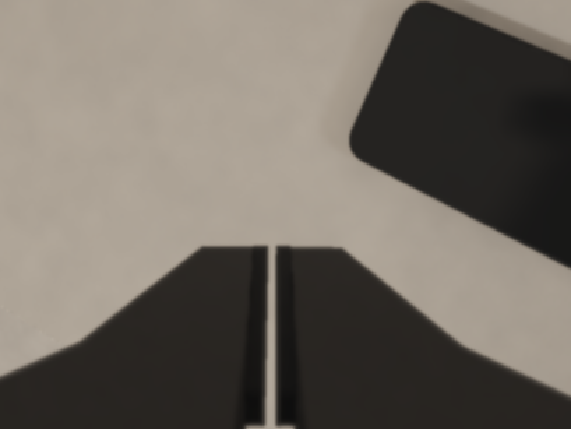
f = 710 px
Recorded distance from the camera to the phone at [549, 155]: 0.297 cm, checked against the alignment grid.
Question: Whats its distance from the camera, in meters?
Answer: About 0.297 m, going by the photo. Is 0.297 cm a typo?

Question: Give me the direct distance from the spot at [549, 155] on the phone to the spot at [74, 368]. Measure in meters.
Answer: Approx. 0.269 m.

